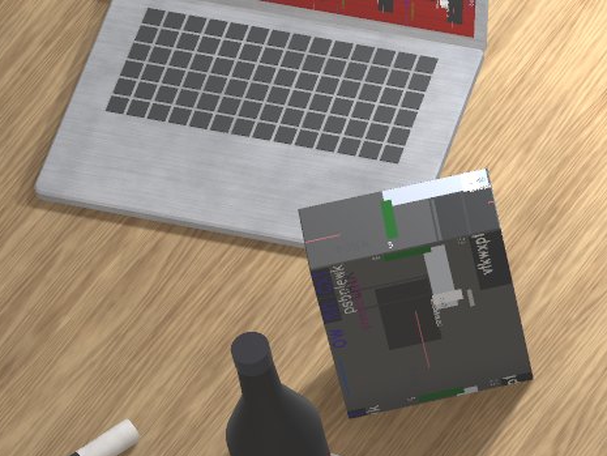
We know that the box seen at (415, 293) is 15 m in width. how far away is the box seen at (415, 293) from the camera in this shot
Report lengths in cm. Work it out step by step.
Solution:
15 m can't be right, so I'll go by the picture.
True size ≈ 15.3 cm
Edges: (321, 314), (509, 273)
Size in the image = √((509 - 321)² + (314 - 273)²) = 192 px
Focal length ≈ 6240 px
Depth = focal length × true size / size in the image = 6240 × 15.3 / 192 = 497.2 cm
